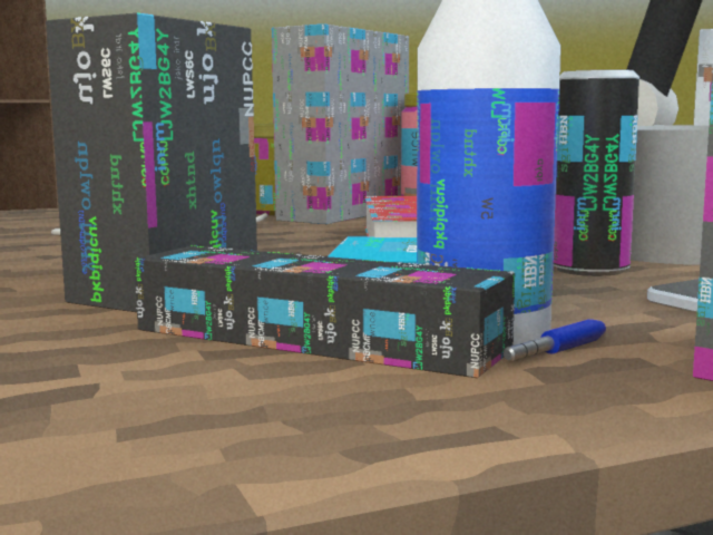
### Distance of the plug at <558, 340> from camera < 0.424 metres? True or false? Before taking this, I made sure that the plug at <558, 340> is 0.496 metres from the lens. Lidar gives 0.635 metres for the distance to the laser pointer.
false

